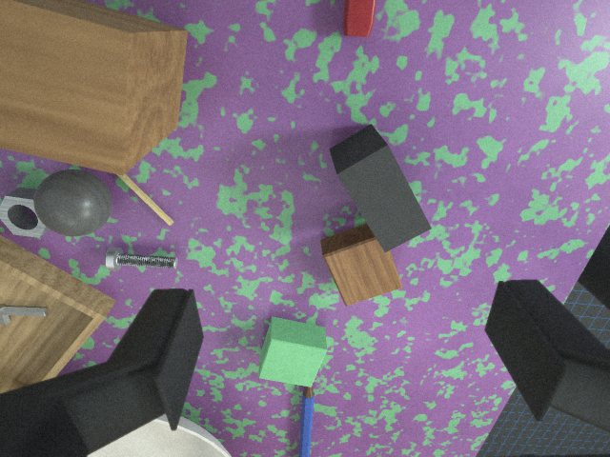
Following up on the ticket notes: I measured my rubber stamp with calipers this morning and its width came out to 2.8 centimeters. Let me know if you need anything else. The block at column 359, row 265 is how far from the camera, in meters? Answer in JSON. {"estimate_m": 0.235}
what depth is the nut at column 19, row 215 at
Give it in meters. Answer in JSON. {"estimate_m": 0.23}
